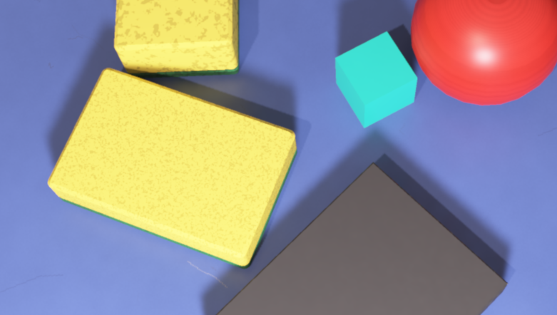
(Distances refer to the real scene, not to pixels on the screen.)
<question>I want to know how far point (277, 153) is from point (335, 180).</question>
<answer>39 mm</answer>
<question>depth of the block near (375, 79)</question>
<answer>496 mm</answer>
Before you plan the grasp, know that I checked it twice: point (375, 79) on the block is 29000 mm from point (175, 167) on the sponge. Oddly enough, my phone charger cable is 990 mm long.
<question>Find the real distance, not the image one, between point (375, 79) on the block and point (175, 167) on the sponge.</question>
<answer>Roughly 111 mm. The 29000 mm figure must have the wrong number or unit.</answer>
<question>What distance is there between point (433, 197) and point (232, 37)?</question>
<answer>133 mm</answer>
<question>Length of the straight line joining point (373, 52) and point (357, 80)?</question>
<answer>18 mm</answer>
